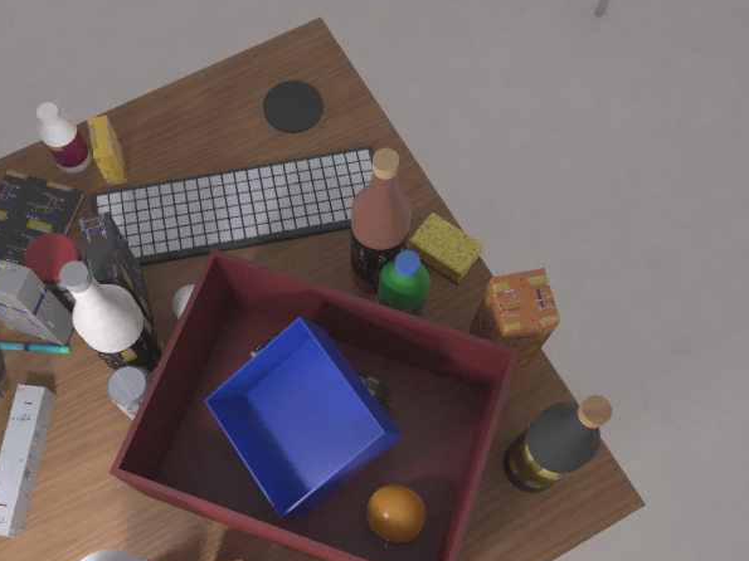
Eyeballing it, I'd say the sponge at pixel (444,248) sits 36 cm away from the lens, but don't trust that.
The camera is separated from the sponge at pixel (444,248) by 114.8 cm.
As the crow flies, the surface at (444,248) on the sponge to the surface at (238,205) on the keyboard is 31.5 cm.
